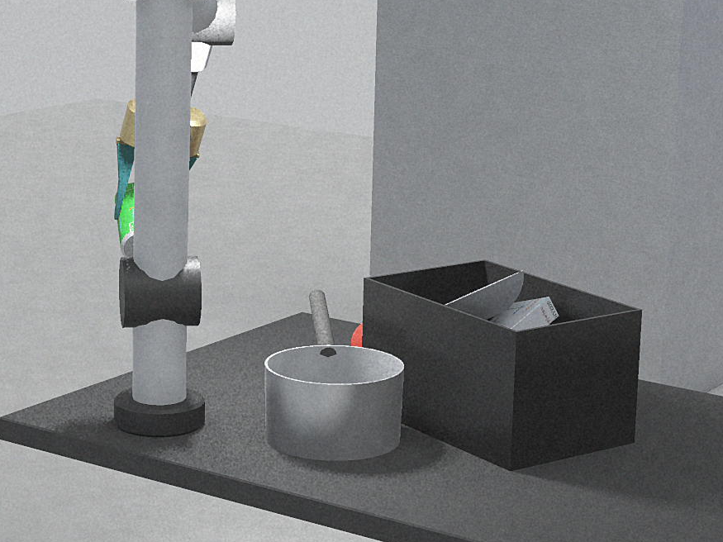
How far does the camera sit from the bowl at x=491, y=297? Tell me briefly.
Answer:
Somewhere near 2.51 metres.
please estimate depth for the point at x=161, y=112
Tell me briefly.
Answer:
2.4 metres.
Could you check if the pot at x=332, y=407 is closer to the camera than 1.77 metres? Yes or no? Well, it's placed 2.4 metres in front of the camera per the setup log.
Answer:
no
